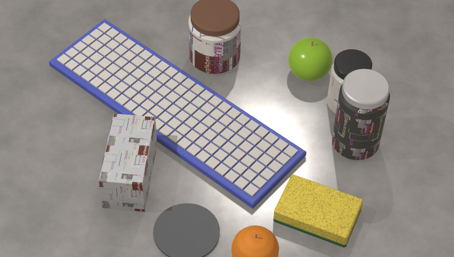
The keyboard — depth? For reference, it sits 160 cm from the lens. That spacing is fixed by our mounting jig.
Based on your figure, 160 cm.
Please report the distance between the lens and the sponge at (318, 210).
Depth: 147 cm.
